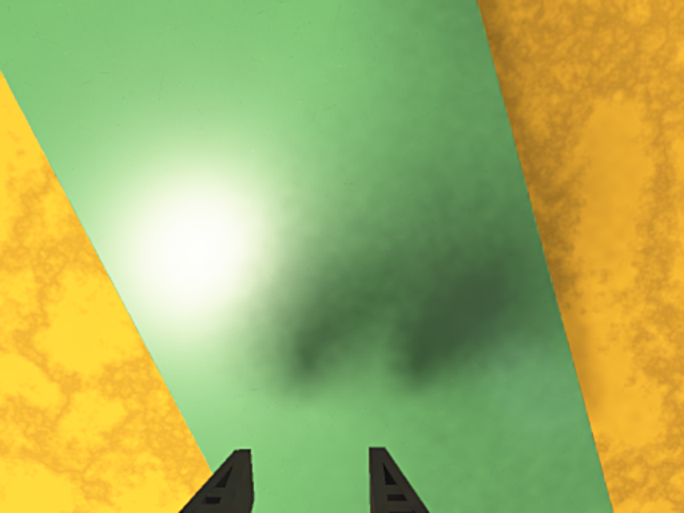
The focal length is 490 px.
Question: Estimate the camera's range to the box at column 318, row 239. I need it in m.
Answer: Approx. 0.149 m.

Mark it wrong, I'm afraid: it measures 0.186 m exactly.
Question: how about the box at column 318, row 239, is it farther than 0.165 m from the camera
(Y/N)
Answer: Y.

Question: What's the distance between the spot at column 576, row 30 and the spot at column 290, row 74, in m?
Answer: Approx. 0.15 m.

